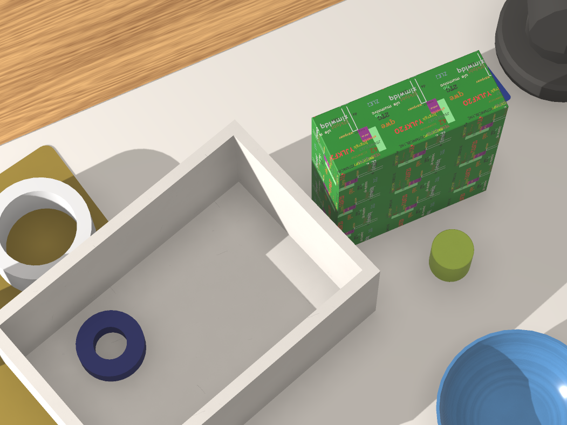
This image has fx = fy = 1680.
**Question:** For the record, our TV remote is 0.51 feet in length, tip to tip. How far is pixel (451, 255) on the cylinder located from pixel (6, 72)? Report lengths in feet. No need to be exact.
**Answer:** approx. 4 feet

